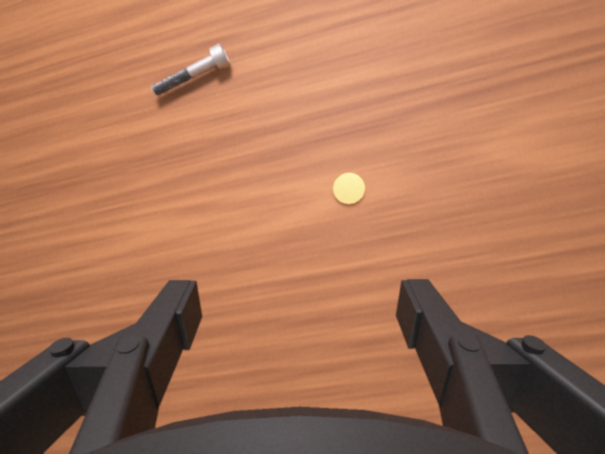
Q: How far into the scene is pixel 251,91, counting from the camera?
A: ~22.8 cm
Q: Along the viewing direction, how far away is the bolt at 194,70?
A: ~22.5 cm
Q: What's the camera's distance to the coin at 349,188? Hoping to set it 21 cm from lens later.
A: ~20.7 cm
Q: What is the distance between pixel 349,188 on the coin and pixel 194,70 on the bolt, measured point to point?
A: ~13.2 cm
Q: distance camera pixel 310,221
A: ~21.1 cm
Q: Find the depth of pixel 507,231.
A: ~19.1 cm
